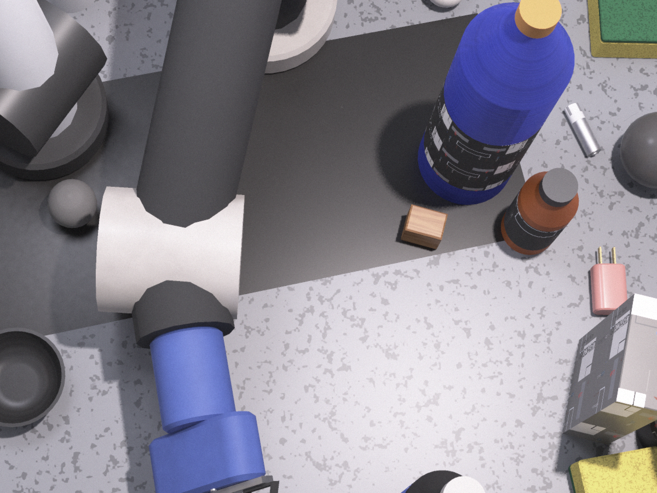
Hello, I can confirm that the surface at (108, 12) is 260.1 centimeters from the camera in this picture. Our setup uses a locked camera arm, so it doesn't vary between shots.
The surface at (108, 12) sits 260.1 centimeters from the camera.
